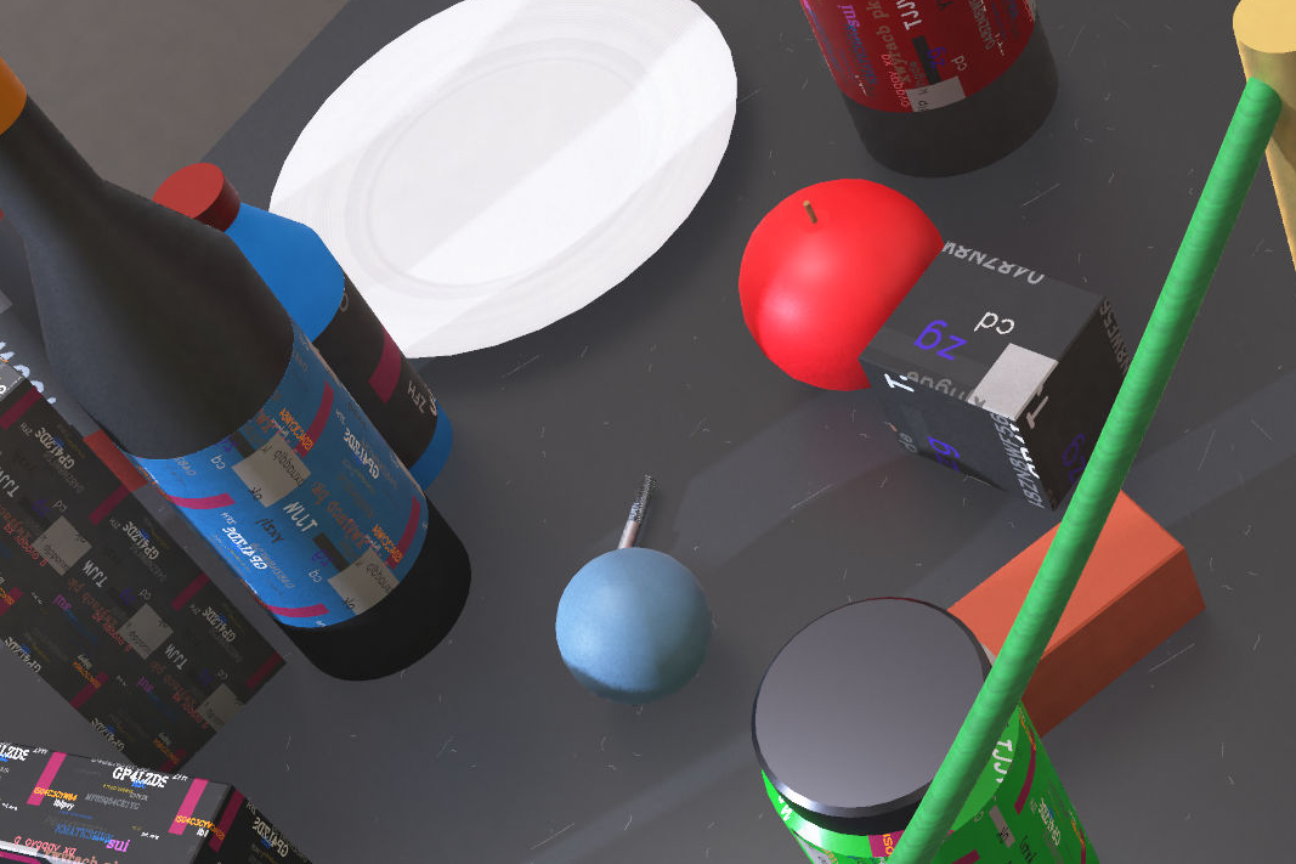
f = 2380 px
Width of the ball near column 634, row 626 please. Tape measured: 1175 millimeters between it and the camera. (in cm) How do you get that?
Distance from the camera ~ 117.5 cm (from the question)
Endpoints: (556, 625), (712, 625)
Size in pixels = 712 - 556 = 156 px
Actual size = distance from the camera * size in pixels / focal length = 117.5 * 156 / 2380 = 7.7 cm
